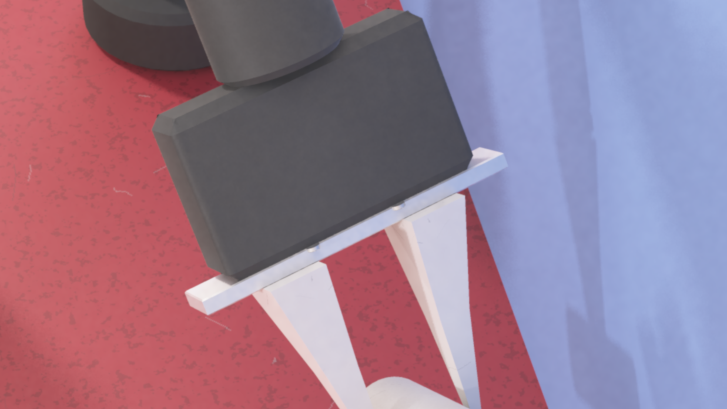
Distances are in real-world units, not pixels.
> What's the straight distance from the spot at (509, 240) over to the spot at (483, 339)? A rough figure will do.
4cm
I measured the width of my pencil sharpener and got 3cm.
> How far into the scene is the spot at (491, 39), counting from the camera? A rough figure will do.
103cm
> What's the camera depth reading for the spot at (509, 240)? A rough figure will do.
105cm
